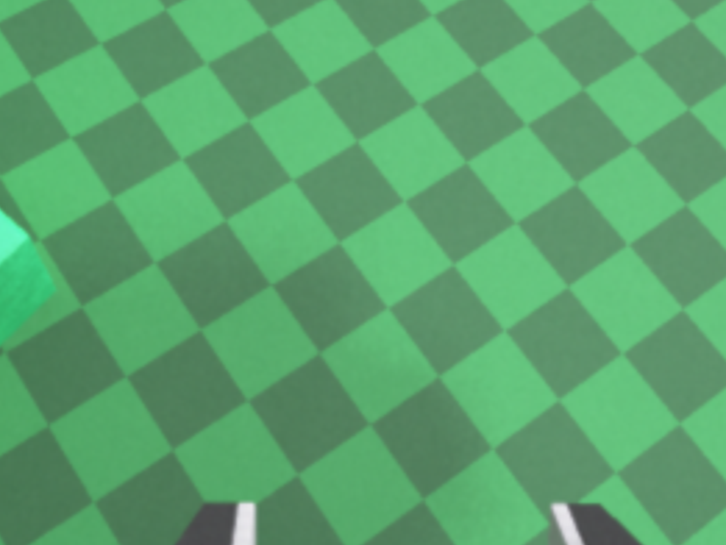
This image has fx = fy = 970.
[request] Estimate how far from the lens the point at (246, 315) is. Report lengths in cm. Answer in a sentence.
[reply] The camera is 16.9 cm from the point at (246, 315).
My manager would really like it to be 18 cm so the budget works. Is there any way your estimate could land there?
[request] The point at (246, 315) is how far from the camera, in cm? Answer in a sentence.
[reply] I'd say 16.9 cm.
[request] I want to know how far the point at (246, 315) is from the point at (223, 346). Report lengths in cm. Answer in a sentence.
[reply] They're about 0.7 cm apart.
